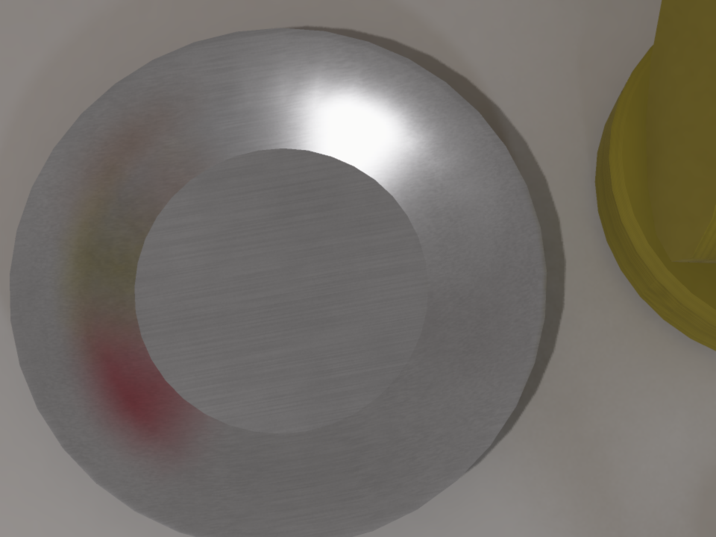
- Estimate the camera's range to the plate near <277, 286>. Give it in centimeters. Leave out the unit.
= 47
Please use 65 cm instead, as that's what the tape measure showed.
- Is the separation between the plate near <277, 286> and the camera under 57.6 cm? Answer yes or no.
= no
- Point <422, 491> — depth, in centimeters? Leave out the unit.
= 59.7
